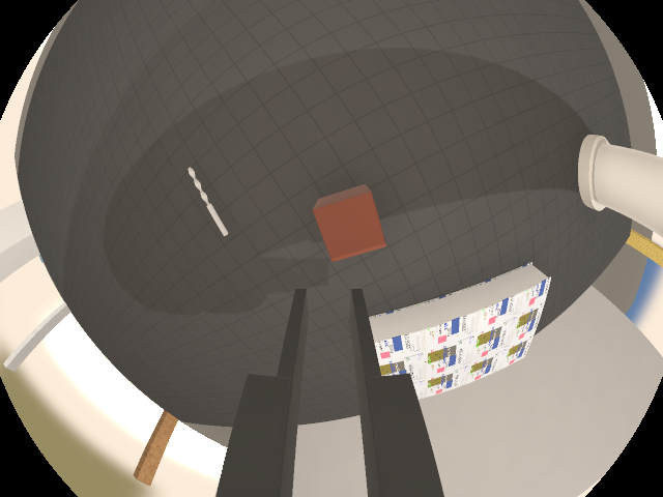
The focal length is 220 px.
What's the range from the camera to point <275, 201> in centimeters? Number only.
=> 15.6
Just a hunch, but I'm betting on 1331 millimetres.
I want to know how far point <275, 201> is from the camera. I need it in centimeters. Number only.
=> 15.6
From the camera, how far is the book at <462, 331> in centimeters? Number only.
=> 15.9
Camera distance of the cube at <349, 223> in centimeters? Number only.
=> 12.5
